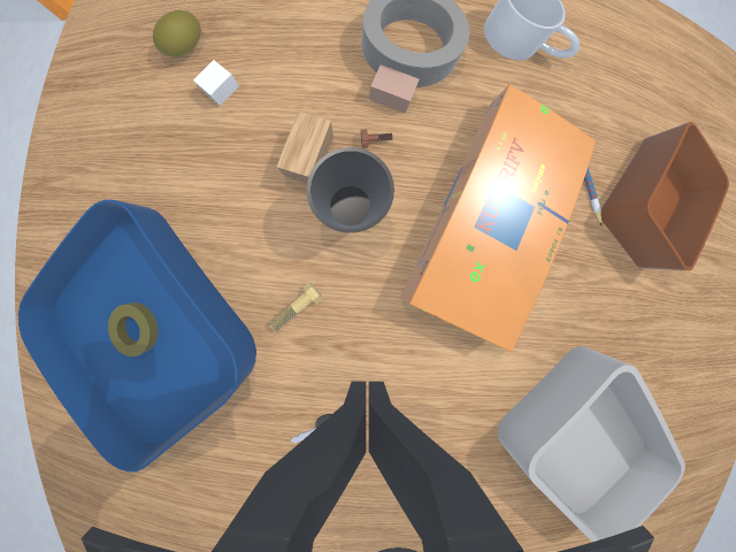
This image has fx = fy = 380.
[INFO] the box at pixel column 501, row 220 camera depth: 32 centimeters.
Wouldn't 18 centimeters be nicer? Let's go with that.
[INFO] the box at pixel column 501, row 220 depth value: 32 centimeters.
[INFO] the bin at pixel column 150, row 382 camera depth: 37 centimeters.
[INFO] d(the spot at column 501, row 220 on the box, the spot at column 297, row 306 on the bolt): 21 centimeters.
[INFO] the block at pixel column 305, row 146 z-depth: 32 centimeters.
